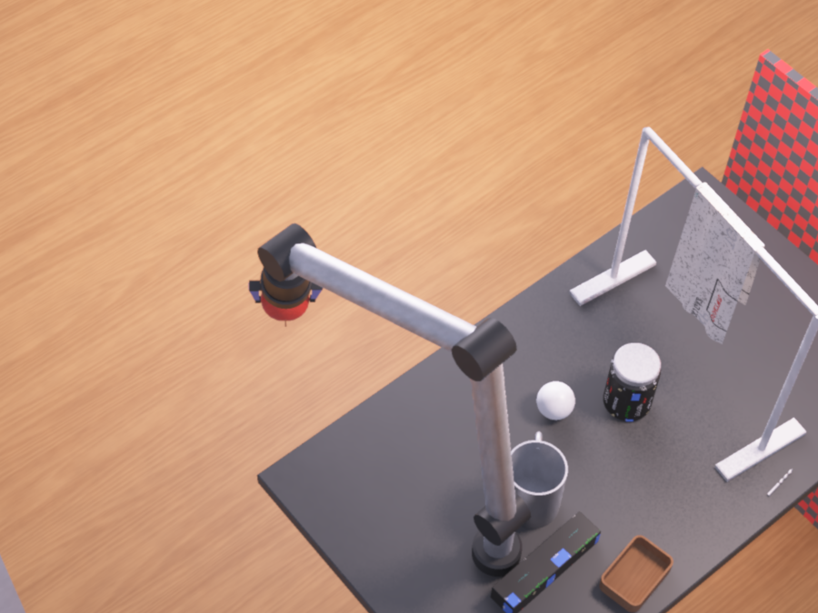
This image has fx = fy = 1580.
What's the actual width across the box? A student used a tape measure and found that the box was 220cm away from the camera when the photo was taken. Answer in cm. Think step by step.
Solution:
Depth ≈ 220.0 cm, as given
Endpoints: (533, 551), (556, 576)
Span in pixels = √((556 - 533)² + (576 - 551)²) = 34 px
Actual span = depth × span in pixels / focal length = 220.0 × 34 / 1580 = 4.7 cm
